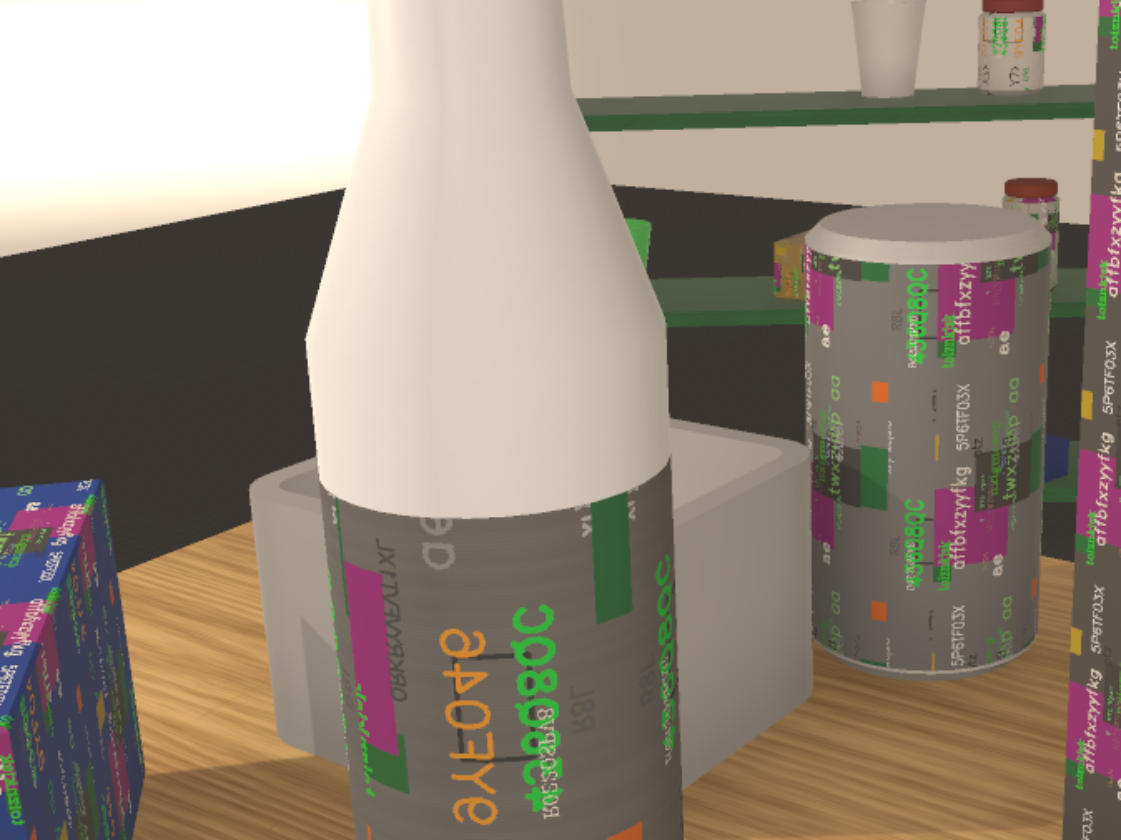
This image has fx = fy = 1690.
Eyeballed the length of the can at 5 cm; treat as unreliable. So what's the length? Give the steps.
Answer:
Depth ~ 46.1 cm
Edges: (928, 203), (928, 679)
Apparent span = 679 - 203 = 476 px
Physical span = depth * apparent span / focal length = 46.1 * 476 / 1690 = 13.0 cm
